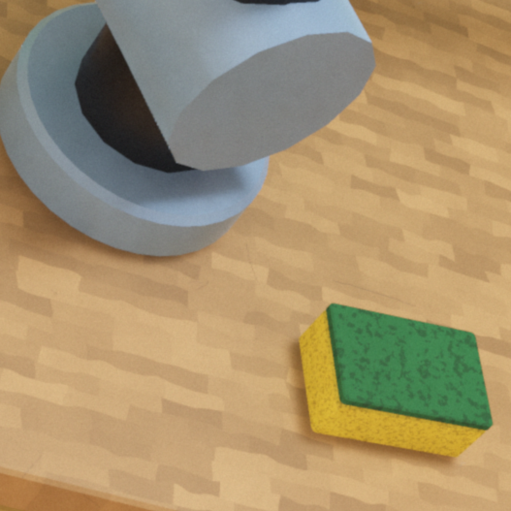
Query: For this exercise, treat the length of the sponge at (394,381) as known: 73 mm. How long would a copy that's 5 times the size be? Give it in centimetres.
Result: 36.5 cm.
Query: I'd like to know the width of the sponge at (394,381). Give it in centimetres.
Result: Approximately 5 cm.
